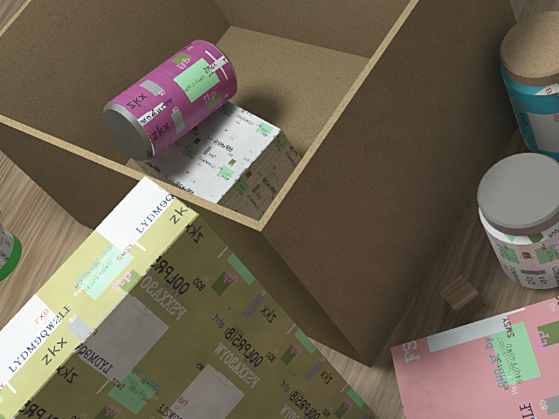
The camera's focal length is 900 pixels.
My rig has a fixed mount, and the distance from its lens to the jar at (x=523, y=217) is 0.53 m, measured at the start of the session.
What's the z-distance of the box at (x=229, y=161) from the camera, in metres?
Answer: 0.69
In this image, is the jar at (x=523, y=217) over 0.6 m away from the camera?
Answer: no
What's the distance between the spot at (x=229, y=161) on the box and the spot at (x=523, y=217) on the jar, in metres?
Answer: 0.25
